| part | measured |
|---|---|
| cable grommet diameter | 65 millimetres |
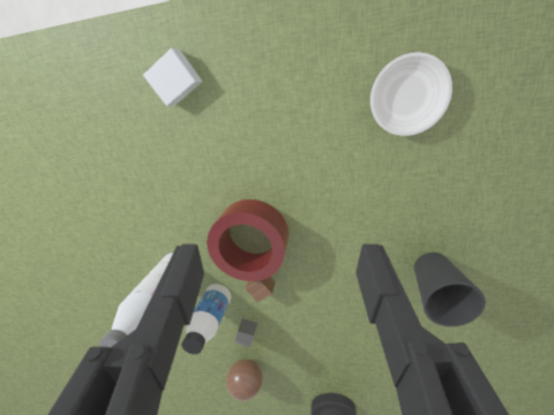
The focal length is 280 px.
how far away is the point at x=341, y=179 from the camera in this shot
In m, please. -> 0.375 m
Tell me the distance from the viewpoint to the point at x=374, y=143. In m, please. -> 0.349 m
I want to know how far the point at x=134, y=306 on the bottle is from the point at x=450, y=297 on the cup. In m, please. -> 0.417 m
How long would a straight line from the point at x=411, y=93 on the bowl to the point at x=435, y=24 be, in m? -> 0.07 m
